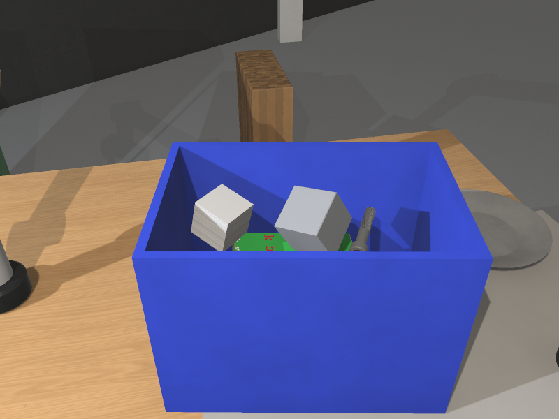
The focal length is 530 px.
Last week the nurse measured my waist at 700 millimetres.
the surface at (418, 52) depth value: 3775 millimetres
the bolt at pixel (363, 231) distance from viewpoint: 572 millimetres
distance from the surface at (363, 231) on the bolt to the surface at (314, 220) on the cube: 87 millimetres
